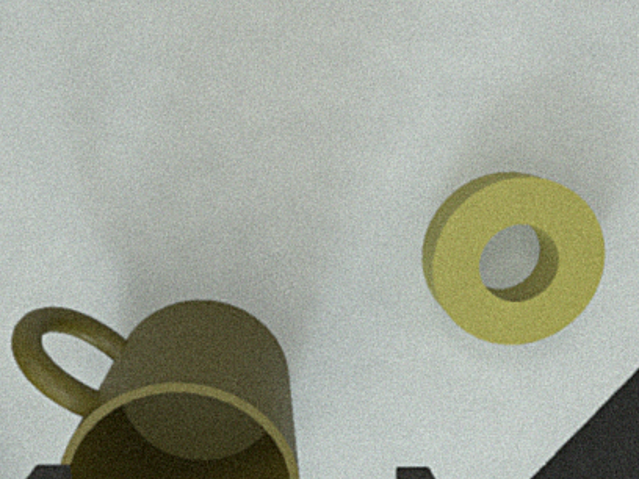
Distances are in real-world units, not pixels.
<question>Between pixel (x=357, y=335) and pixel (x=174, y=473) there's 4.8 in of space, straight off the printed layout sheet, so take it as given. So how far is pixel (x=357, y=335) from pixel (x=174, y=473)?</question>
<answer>4.8 in.</answer>
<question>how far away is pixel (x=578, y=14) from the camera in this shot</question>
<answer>Approximately 13.1 in.</answer>
